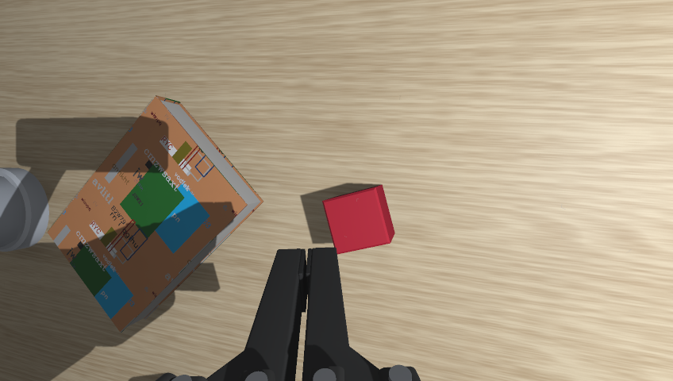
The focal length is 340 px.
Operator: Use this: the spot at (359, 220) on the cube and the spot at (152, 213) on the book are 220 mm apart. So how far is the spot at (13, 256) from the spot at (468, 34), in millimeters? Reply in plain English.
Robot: A string stretched from the spot at (13, 256) to the spot at (468, 34) would measure 617 mm.
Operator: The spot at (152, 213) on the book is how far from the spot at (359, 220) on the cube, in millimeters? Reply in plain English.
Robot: The spot at (359, 220) on the cube and the spot at (152, 213) on the book are 220 mm apart.
